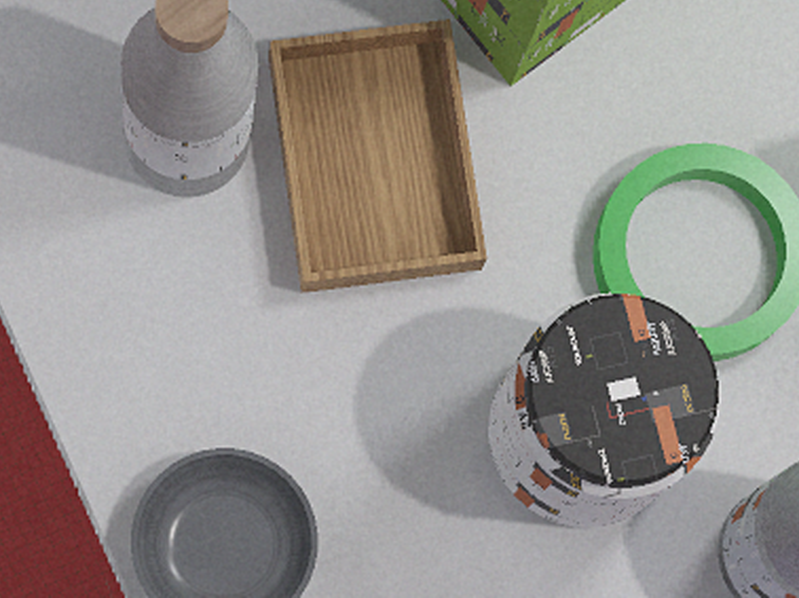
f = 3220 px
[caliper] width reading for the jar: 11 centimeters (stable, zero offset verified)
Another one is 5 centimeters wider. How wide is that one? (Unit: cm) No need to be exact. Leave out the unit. 16
